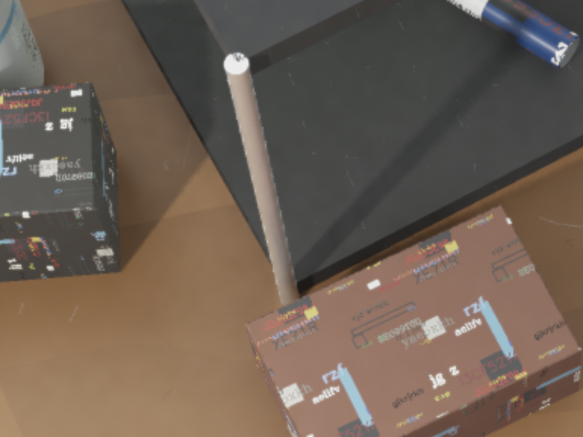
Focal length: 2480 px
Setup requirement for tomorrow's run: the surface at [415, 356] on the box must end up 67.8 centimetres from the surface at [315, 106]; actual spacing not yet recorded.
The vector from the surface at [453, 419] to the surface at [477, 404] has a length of 1.3 centimetres.
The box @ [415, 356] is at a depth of 107.6 centimetres.
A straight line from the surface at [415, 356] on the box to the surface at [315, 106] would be 15.5 centimetres long.
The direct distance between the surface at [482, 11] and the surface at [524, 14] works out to 2.1 centimetres.
